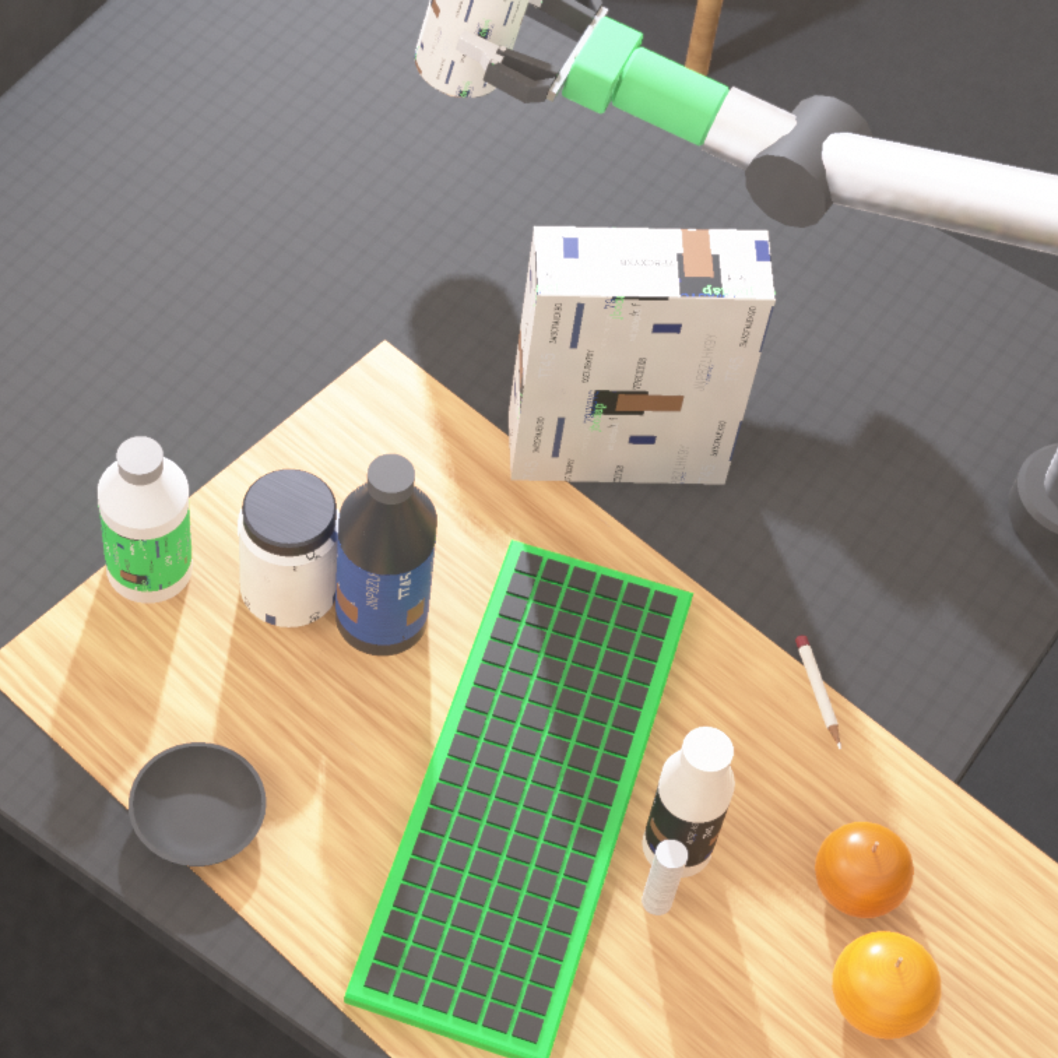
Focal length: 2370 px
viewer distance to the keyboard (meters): 1.53
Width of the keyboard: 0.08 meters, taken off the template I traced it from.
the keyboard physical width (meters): 0.08
